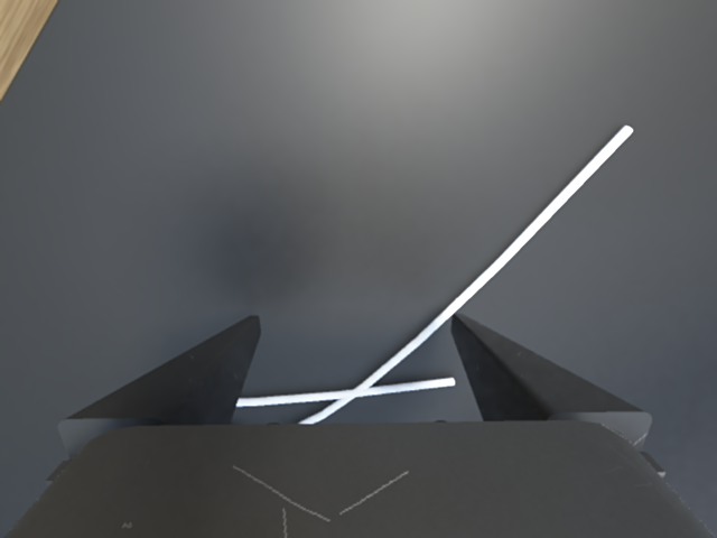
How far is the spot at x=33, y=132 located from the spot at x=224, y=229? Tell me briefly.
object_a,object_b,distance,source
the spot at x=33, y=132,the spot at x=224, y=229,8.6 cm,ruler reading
Straight line: 8.6 cm.

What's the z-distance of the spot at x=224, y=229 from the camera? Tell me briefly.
The camera is 17.1 cm from the spot at x=224, y=229.

